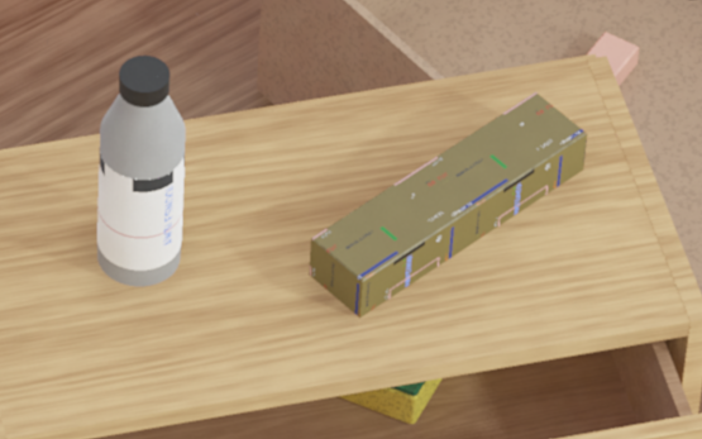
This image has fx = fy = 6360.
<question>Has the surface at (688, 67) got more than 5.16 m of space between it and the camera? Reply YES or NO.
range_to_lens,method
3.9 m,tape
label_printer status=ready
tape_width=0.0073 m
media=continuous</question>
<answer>NO.</answer>
